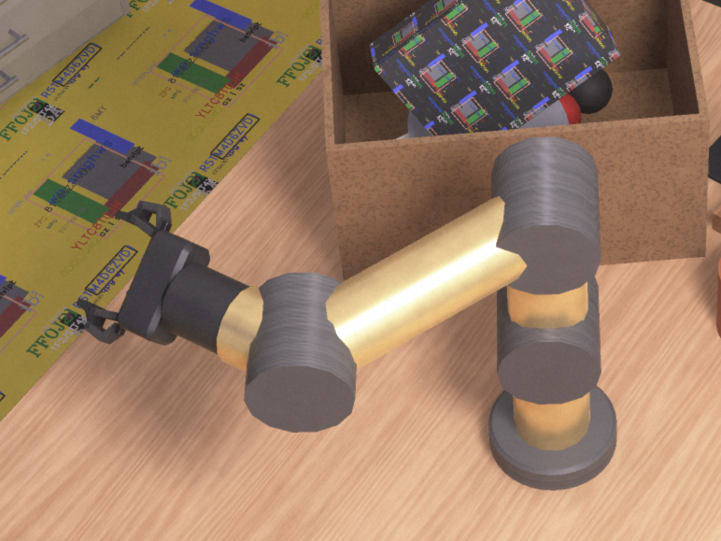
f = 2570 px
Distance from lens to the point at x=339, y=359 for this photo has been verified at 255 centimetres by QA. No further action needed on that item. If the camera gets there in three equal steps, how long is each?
That would be 85 centimetres.

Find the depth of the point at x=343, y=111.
The depth is 326 centimetres.

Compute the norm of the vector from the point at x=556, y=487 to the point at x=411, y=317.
I get 40 centimetres.

